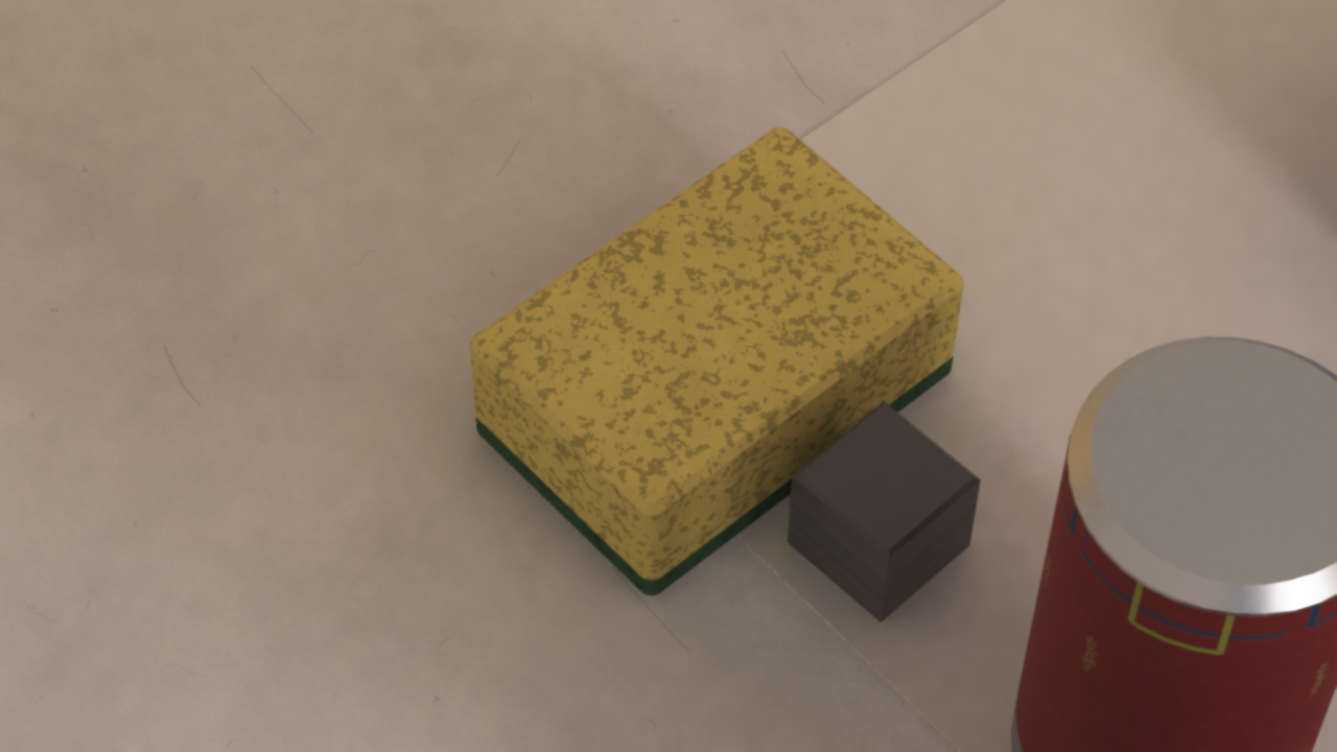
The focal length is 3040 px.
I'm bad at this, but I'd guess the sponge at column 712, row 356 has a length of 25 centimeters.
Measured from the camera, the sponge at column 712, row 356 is 71.6 centimeters away.
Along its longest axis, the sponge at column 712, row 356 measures 10.9 centimeters.
